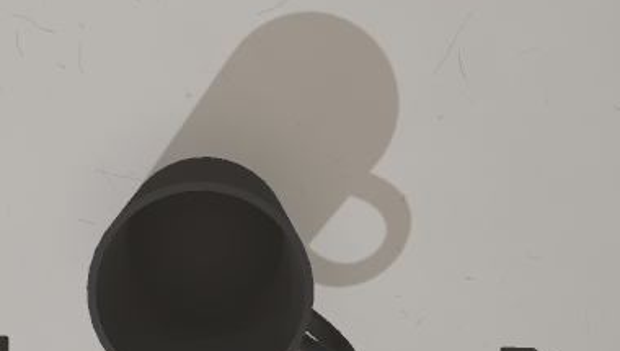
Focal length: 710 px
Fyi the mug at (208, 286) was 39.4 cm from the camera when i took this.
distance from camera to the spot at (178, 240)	38.9 cm
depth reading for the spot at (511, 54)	40.5 cm
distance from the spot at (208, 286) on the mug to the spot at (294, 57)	13.5 cm
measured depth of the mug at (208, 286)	39.4 cm
